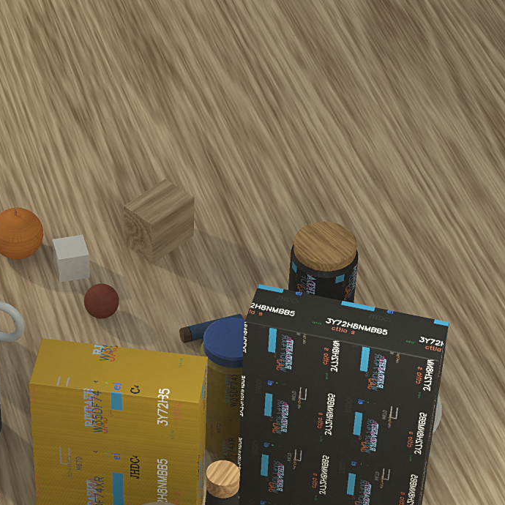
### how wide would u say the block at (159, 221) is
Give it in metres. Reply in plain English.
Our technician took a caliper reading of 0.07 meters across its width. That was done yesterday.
0.07 meters, as you mentioned.

